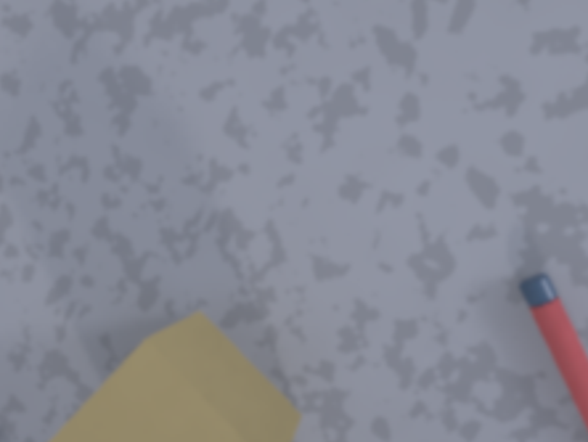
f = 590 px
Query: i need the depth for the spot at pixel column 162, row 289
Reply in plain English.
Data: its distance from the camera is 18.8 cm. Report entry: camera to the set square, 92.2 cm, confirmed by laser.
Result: 18.8 cm, going by the figure you gave.
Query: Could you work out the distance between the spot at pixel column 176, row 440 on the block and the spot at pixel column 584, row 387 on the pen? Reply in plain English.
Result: I get 11 cm.
